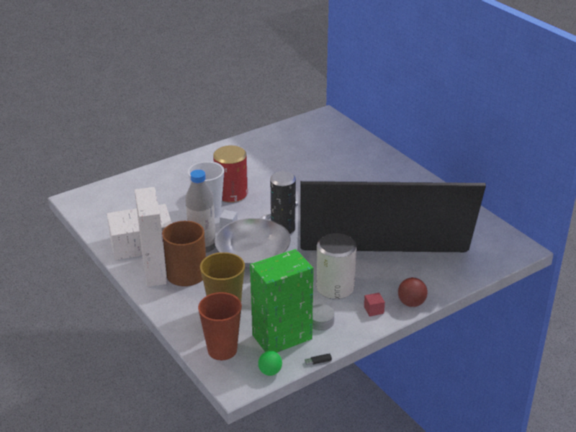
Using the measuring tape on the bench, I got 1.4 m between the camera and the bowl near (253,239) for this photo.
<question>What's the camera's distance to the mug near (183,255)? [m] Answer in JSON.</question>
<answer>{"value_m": 1.28}</answer>
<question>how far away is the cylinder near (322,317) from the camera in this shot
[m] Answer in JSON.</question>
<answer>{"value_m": 1.24}</answer>
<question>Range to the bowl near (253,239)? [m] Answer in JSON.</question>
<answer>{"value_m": 1.4}</answer>
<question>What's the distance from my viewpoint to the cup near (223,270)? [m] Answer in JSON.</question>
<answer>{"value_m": 1.26}</answer>
